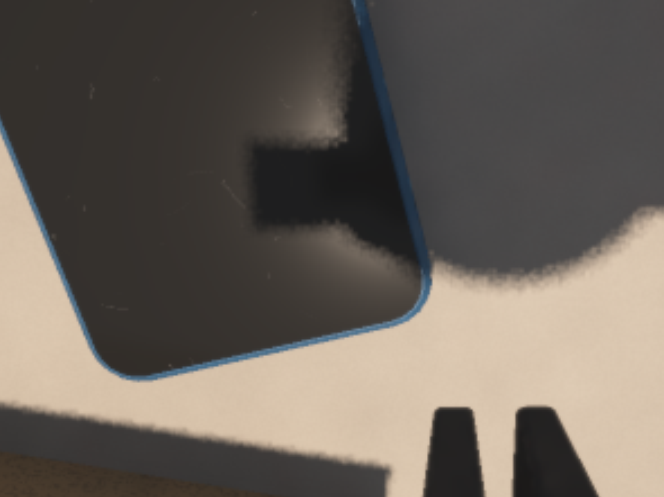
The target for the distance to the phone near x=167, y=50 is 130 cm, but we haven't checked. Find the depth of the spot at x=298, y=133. Approximately 16.7 cm.
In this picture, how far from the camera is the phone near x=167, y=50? The phone near x=167, y=50 sits about 16.6 cm away.
